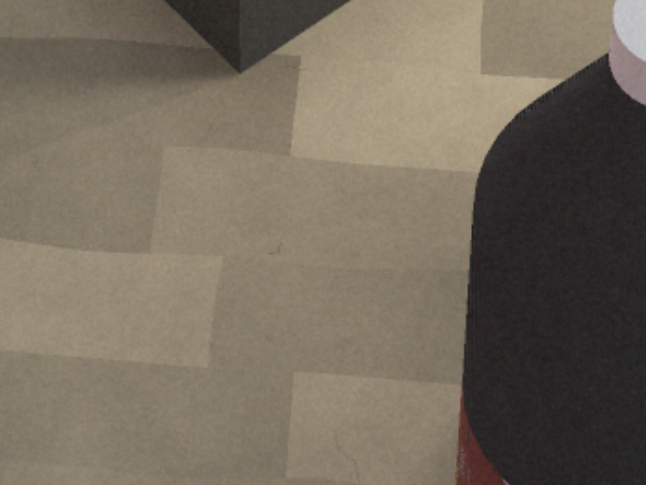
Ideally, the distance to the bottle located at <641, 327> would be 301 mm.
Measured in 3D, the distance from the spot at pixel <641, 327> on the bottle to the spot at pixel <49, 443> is 309 mm.
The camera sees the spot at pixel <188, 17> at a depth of 1421 mm.
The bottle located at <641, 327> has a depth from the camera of 1074 mm.
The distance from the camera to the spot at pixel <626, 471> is 1118 mm.
